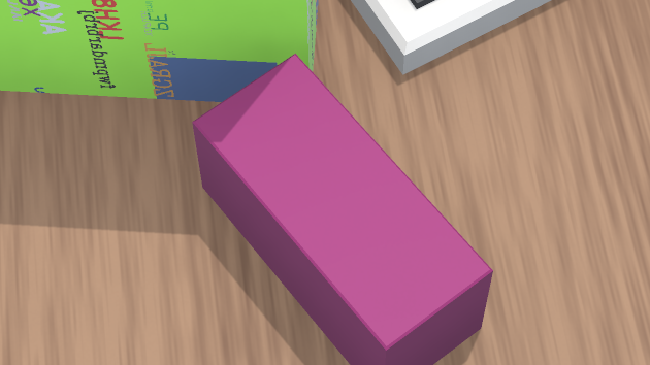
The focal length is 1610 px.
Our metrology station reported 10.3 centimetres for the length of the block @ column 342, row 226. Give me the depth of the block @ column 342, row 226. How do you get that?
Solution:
Physical size = 10.3 cm (given)
Endpoints: (235, 94), (449, 351)
Size in pixels = sqrt((449 - 235)^2 + (351 - 94)^2) = 334 px
Depth = focal length * physical size / size in pixels = 1610 * 10.3 / 334 = 49.6 cm
